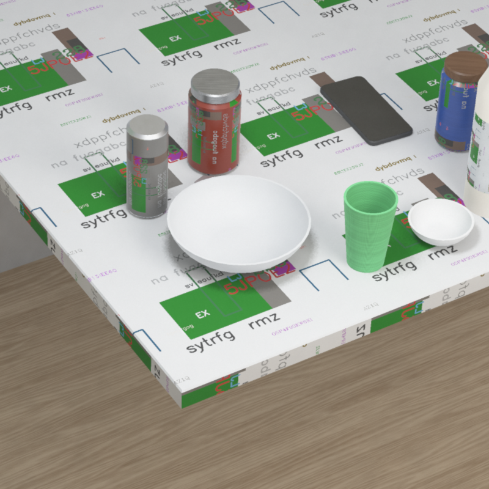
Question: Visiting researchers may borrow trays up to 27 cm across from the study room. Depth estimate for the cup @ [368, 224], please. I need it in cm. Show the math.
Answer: Actual size: about 5.9 cm
Endpoints: (345, 226), (392, 226)
Size in pixels = 392 - 345 = 47 px
Focal length: about 2020 px
Distance = focal length * actual size / size in pixels = 2020 * 5.9 / 47 = 253.6 cm
